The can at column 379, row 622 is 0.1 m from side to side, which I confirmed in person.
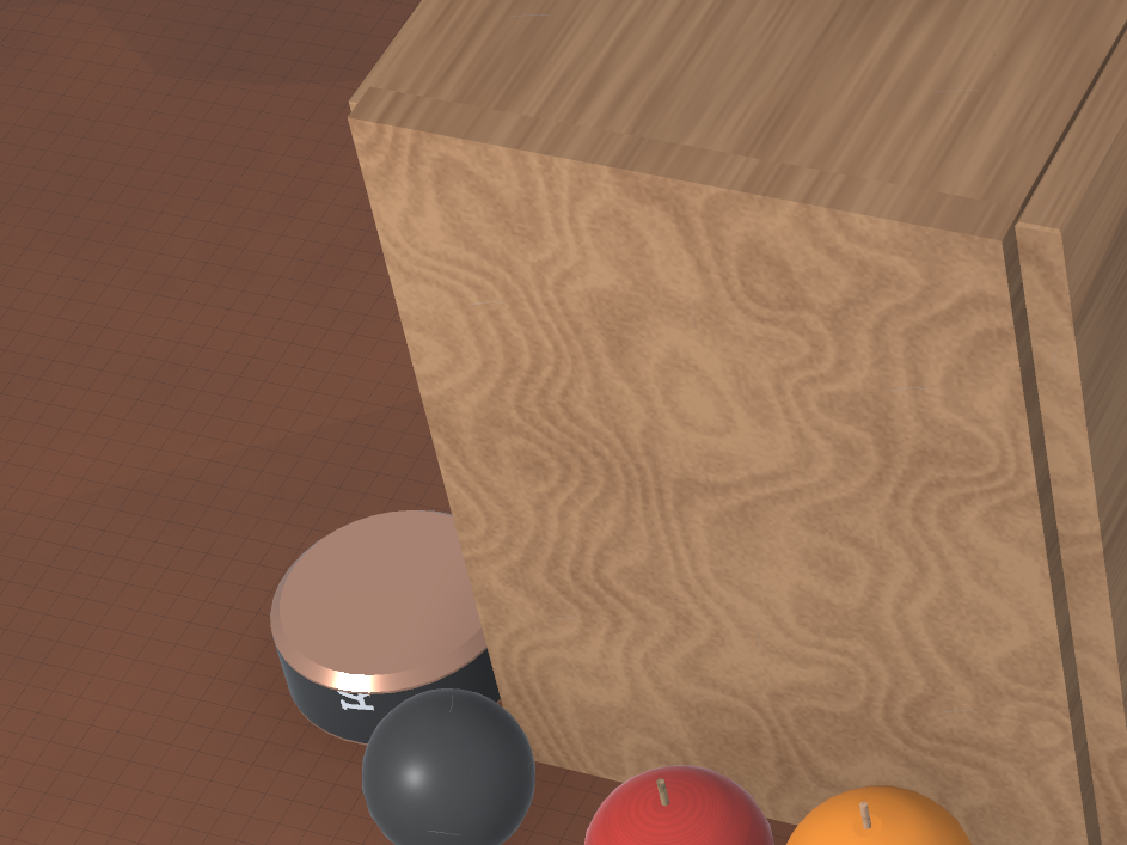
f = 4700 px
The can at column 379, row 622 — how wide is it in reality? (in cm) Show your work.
Actual size = 10.0 cm (your figure)
So the width is 10.0 cm.
